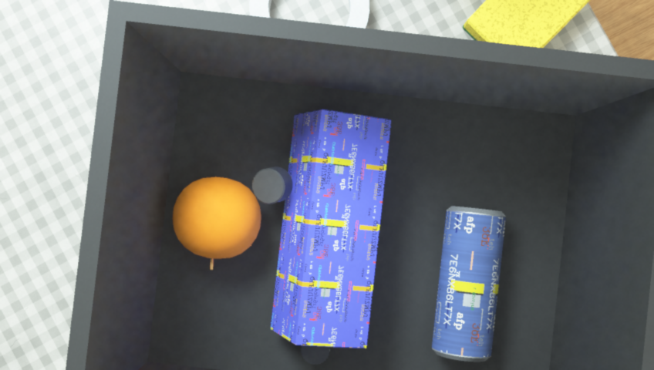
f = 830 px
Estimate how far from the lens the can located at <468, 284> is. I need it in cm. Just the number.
72.9
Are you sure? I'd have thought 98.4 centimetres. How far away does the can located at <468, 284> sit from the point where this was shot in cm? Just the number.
72.9
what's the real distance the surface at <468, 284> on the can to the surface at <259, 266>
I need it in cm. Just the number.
19.4
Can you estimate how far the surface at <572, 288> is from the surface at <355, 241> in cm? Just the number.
20
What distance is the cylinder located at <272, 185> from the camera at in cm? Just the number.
73
